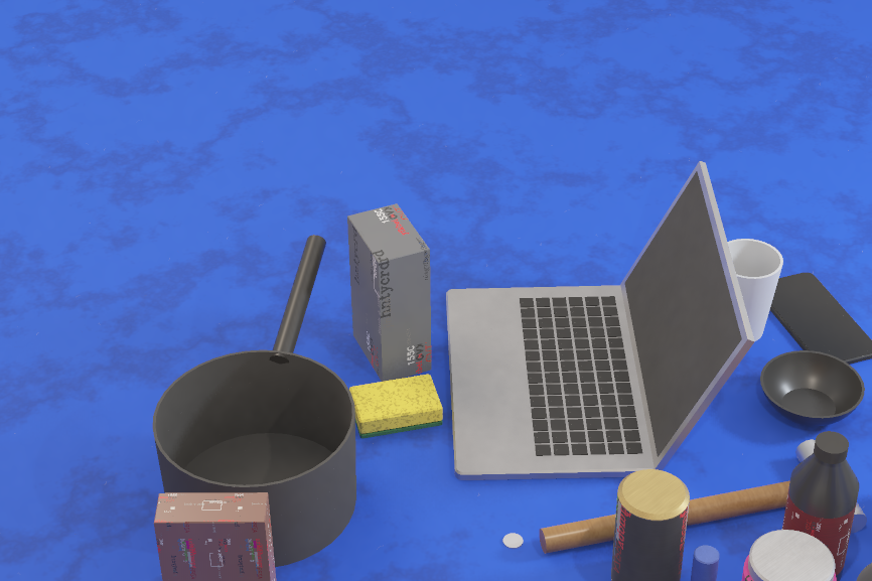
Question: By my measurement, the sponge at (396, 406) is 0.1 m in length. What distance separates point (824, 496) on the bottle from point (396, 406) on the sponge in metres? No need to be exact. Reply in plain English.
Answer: The straight-line distance between point (824, 496) on the bottle and point (396, 406) on the sponge is 0.5 m.

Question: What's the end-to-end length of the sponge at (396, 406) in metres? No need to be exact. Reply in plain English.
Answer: The overall length of the sponge at (396, 406) works out to 0.1 m.

